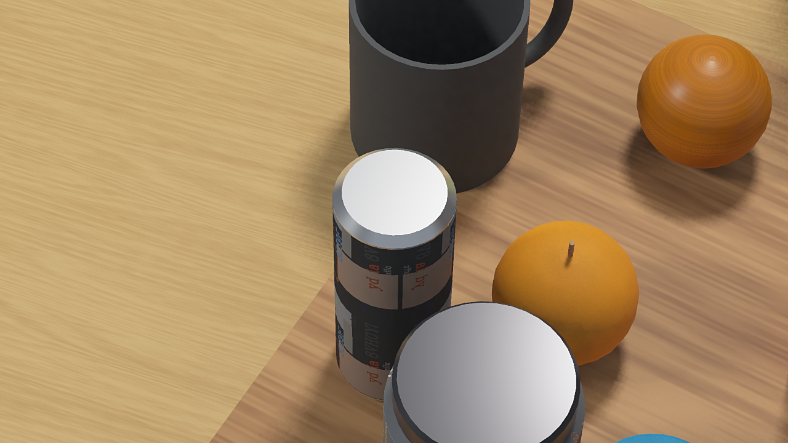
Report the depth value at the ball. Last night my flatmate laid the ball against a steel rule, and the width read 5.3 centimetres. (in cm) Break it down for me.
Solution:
Actual size ≈ 5.3 cm, as given
Edge pixels: (636, 101), (771, 101)
Size in the image = 771 - 636 = 135 px
Focal length ≈ 2150 px
Distance from the camera = focal length * actual size / size in the image = 2150 * 5.3 / 135 = 84.4 cm
